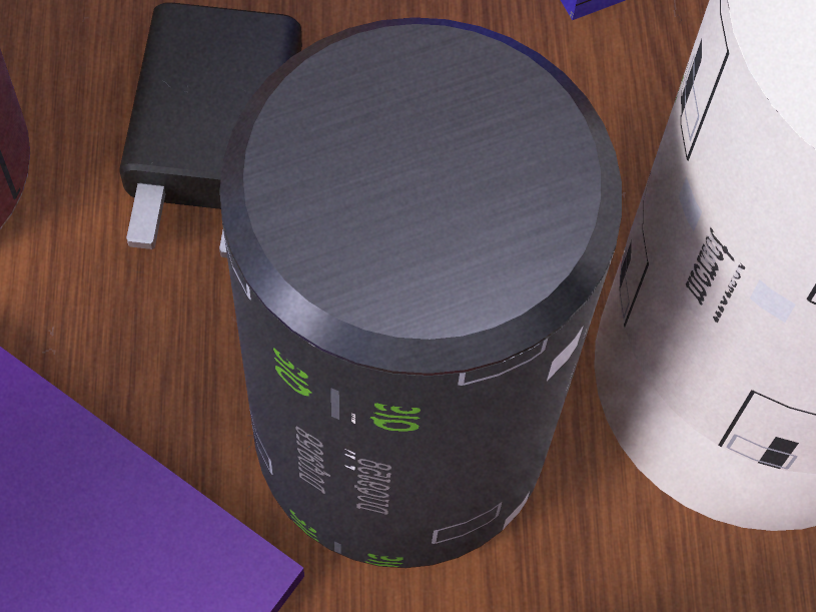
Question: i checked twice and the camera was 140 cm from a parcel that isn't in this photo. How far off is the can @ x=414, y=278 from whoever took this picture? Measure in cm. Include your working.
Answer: Real size ~ 6.4 cm
Edges: (224, 229), (581, 347)
Apparent size = sqrt((581 - 224)**2 + (347 - 229)**2) = 376 px
Focal length ~ 1650 px
Distance = focal length * real size / apparent size = 1650 * 6.4 / 376 = 28.1 cm
